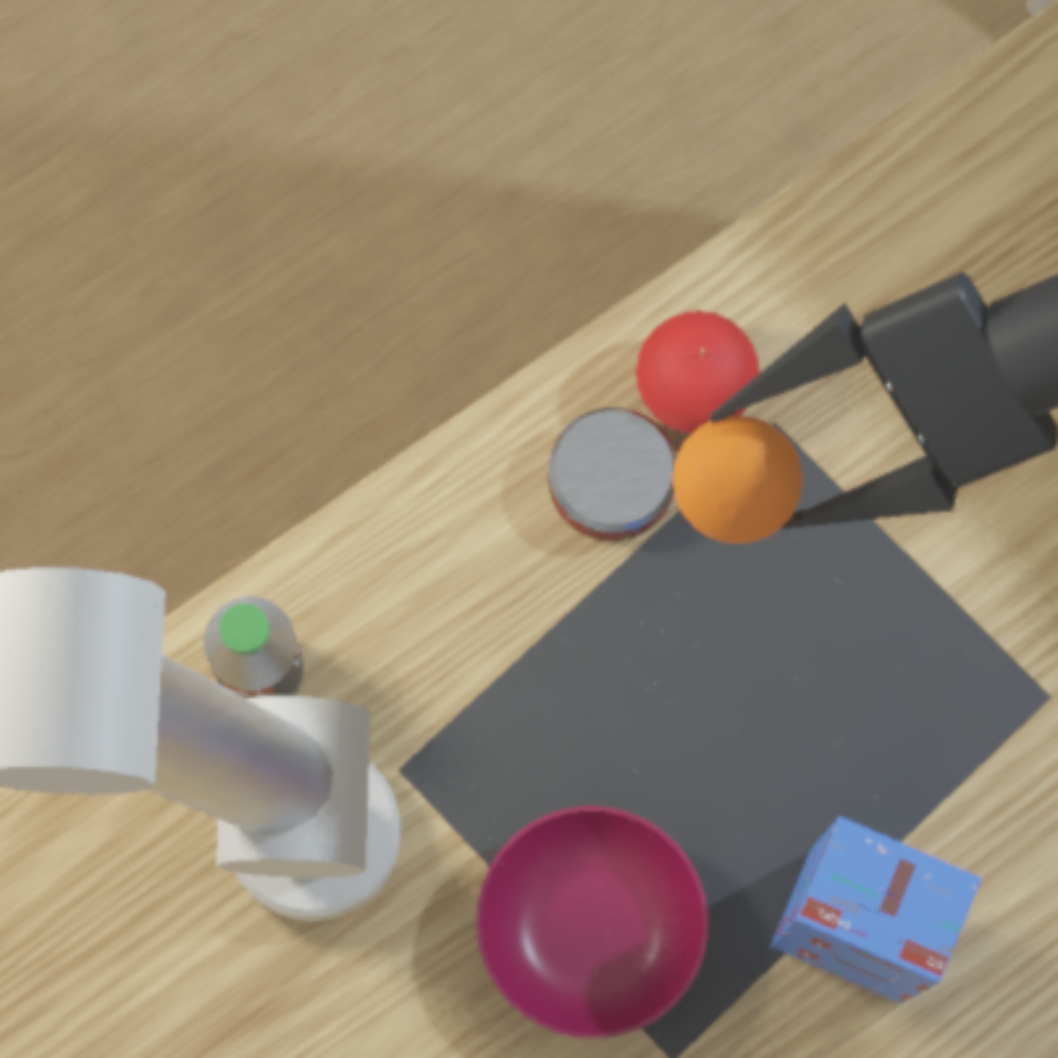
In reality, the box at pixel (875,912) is 0.1m wide.
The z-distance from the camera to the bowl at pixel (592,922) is 1.8m.
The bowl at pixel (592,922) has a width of 0.15m.
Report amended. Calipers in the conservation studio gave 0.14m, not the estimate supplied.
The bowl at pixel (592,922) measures 0.14m across.
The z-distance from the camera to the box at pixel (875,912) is 1.59m.
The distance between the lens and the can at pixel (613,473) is 1.76m.
